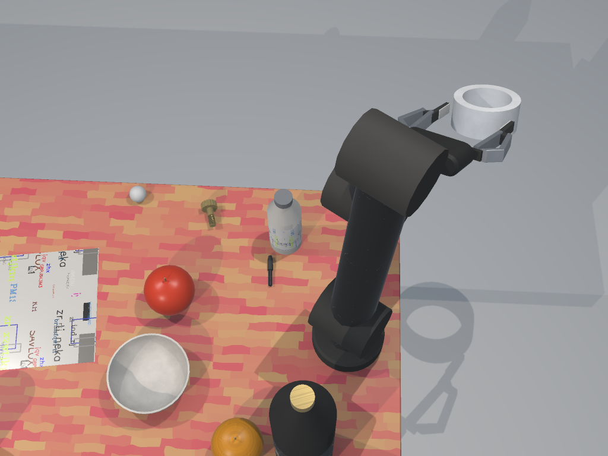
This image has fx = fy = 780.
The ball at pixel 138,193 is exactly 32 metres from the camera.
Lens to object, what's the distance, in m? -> It looks closer to 1.4 metres, so I'd double-check that 32 metres.
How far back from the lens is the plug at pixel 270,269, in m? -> 1.35 metres.
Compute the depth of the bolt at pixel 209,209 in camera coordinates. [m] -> 1.392 metres.
